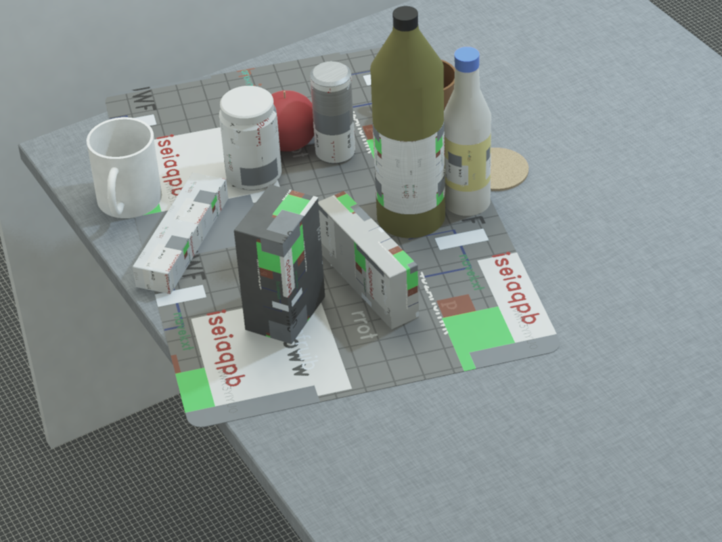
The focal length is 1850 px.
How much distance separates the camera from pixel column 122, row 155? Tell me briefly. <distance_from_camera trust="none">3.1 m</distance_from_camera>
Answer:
Depth: 2.42 m.
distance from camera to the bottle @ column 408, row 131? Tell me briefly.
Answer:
Estimated at 2.22 m.
